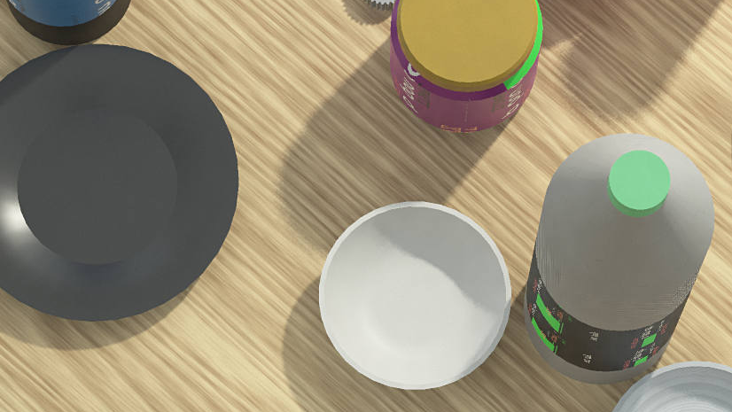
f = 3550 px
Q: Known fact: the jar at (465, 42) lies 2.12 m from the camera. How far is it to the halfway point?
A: 1.06 m.
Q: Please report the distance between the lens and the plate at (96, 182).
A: About 2.2 m.
